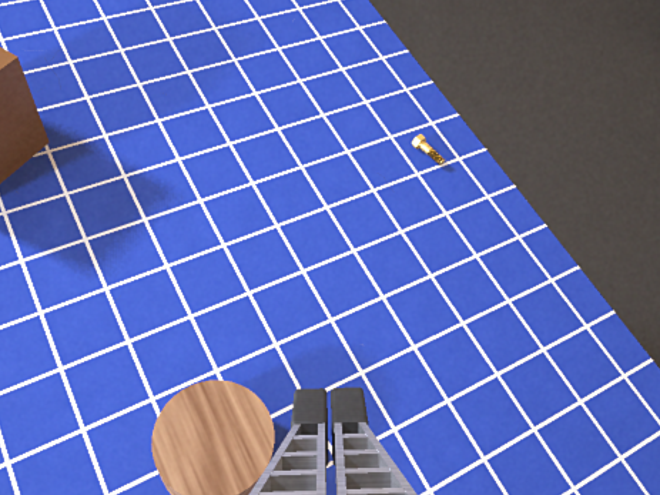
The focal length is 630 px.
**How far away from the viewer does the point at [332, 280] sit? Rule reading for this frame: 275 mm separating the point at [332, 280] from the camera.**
275 mm

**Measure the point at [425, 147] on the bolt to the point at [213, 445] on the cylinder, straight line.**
About 182 mm

